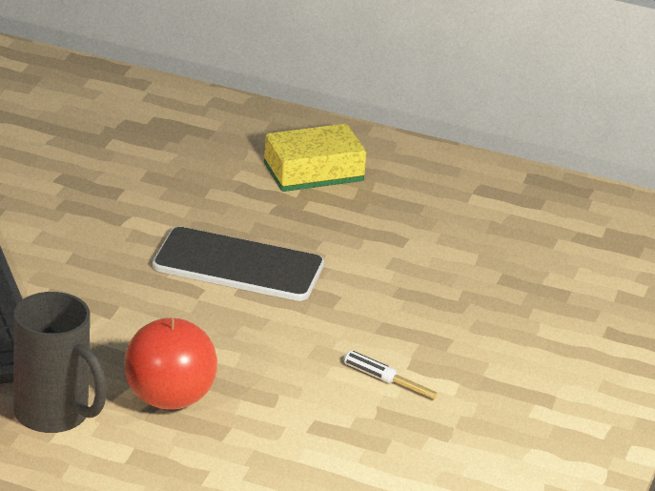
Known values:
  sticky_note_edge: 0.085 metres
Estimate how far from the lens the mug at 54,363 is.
2.1 metres

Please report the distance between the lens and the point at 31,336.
2.09 metres

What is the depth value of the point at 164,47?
2.87 metres

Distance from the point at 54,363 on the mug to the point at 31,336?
0.03 metres

